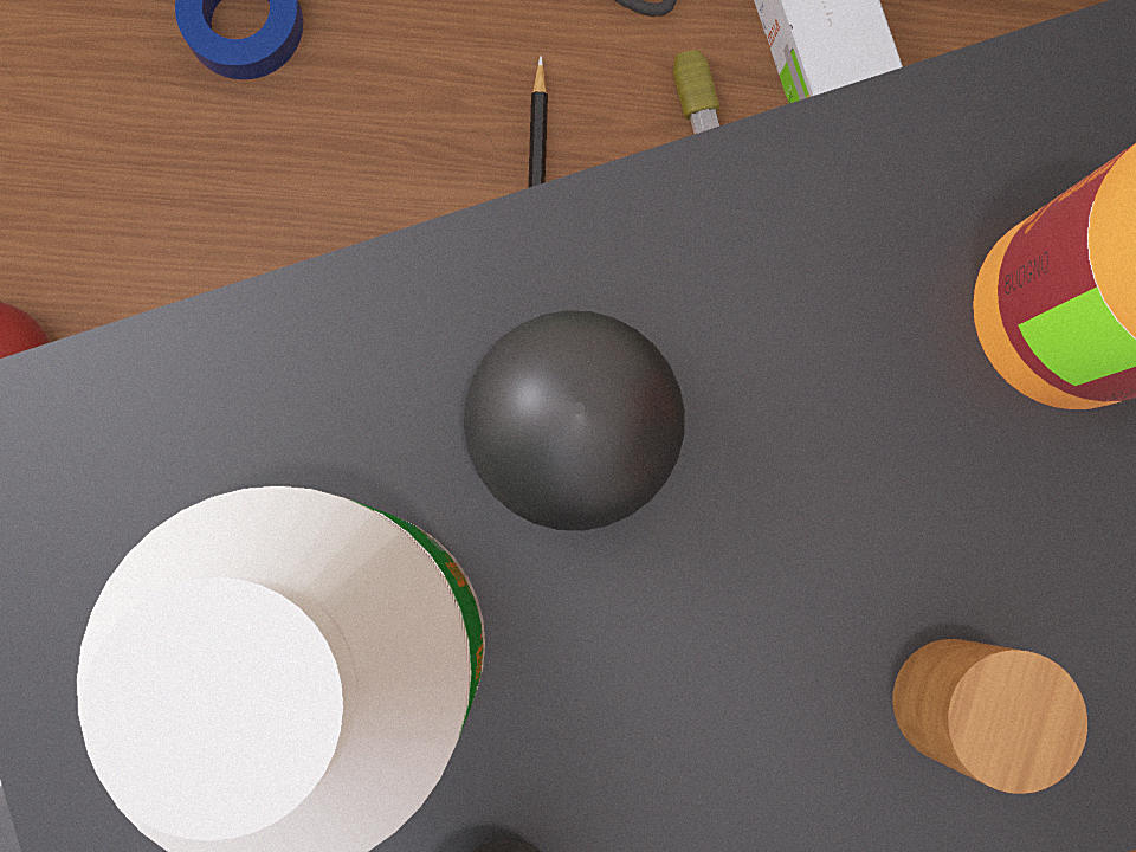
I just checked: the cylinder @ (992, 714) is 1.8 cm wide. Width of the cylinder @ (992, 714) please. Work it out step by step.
True size ≈ 1.8 cm, as given
No estimate is needed, so the answer is 1.8 cm.
